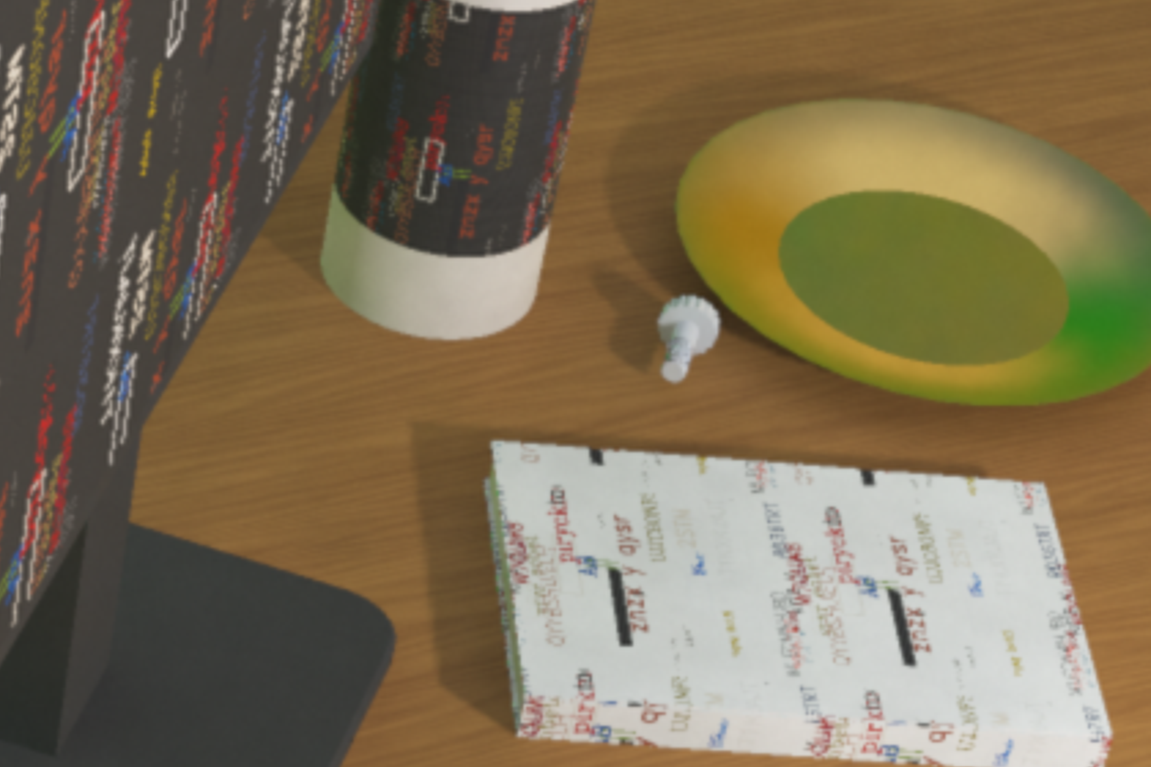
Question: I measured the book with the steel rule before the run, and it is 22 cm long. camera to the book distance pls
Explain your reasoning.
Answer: Physical size ≈ 22.0 cm (as stated)
Edges: (500, 588), (1080, 628)
Size in the image = √((1080 - 500)² + (628 - 588)²) = 581 px
Focal length ≈ 4810 px
Distance from the camera = focal length · physical size / size in the image = 4810 · 22.0 / 581 = 182.1 cm
